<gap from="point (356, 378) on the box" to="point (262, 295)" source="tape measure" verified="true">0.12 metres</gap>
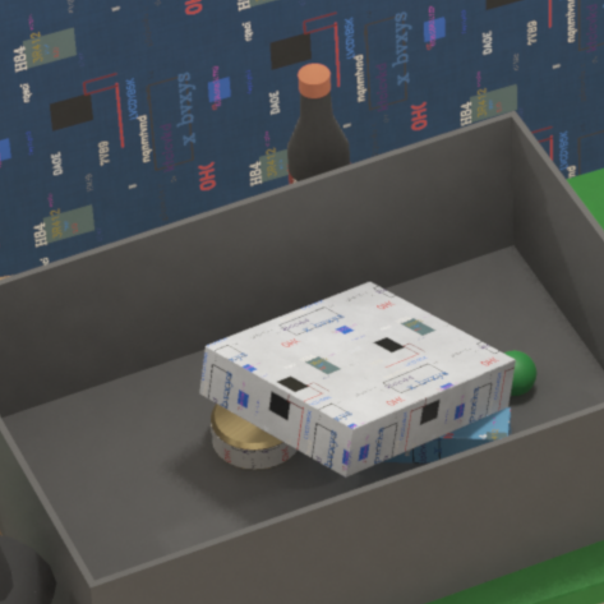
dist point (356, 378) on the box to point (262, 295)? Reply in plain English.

The Euclidean distance from point (356, 378) on the box to point (262, 295) measures 0.12 metres.

